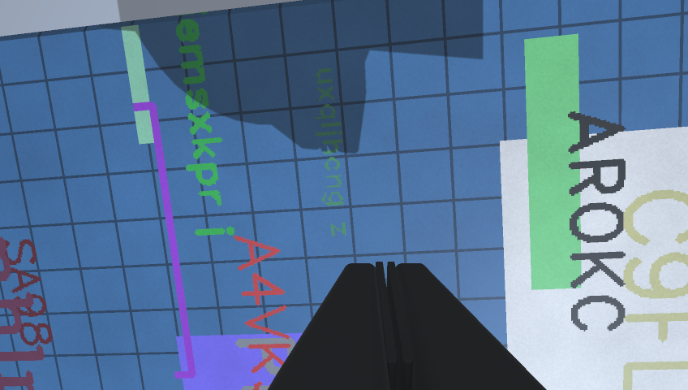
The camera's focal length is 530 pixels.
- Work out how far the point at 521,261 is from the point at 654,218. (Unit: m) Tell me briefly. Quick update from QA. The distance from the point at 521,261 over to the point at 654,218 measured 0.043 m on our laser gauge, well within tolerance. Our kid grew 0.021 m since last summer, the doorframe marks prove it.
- It comes to 0.043 m.
